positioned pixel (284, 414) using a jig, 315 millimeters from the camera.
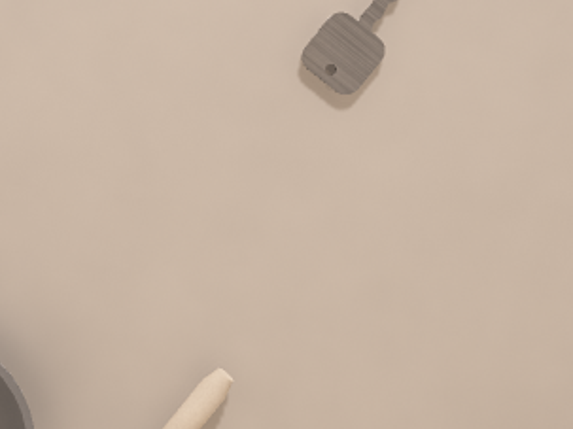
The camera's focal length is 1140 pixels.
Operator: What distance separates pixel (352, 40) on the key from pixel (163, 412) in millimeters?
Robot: 113 millimeters
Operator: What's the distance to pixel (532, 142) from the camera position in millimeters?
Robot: 308 millimeters
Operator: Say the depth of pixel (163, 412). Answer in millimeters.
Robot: 313 millimeters
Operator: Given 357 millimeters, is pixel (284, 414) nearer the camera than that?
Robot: Yes
